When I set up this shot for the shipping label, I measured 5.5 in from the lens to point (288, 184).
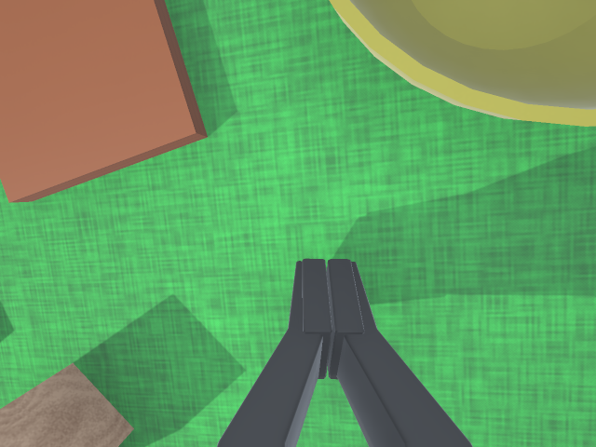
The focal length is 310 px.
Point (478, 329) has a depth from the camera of 5.3 in.
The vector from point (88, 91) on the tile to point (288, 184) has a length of 3.9 in.
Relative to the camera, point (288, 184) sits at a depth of 5.5 in.
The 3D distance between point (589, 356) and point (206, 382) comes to 6.8 in.
